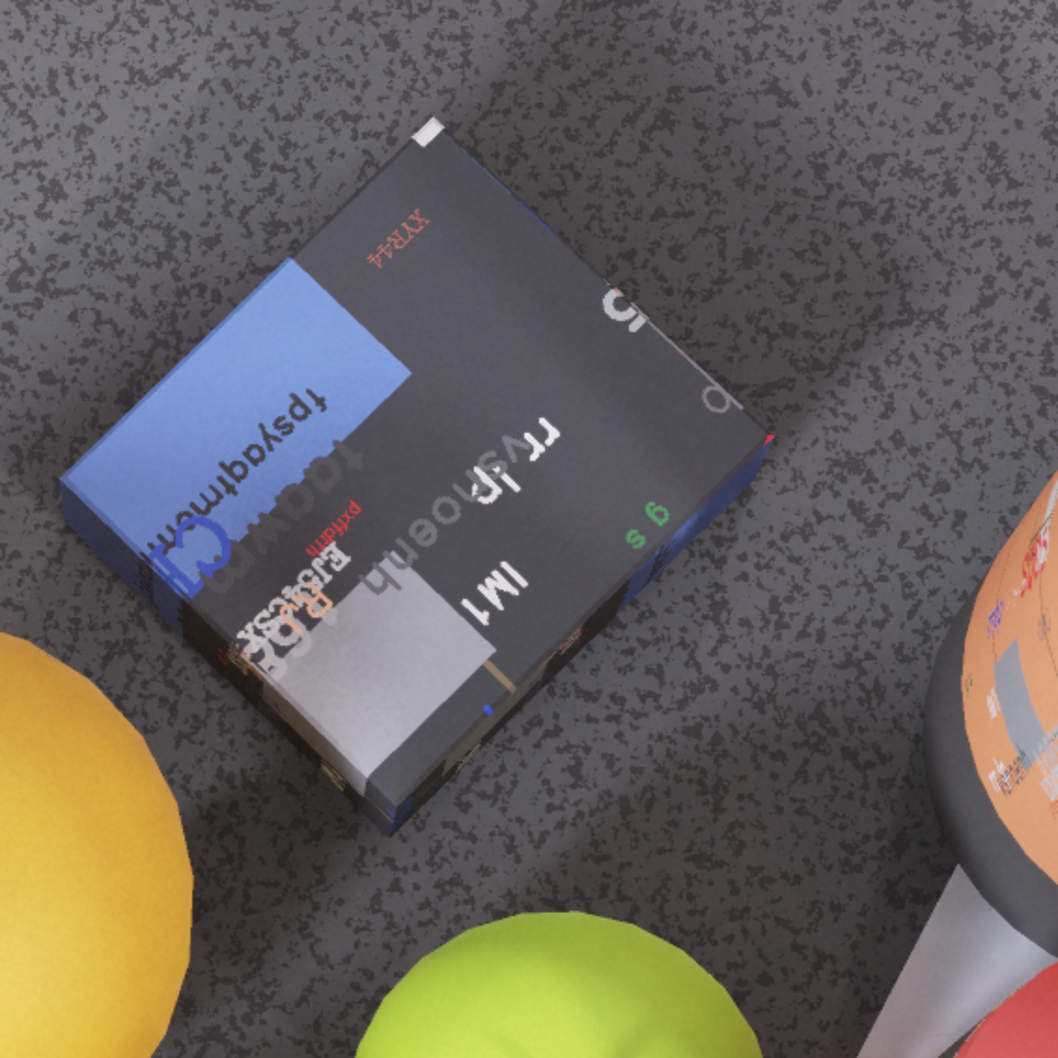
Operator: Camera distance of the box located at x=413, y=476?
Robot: I'd estimate 73 centimeters.
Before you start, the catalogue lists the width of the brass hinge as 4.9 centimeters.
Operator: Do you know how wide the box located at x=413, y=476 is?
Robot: It's about 8.2 centimeters across.
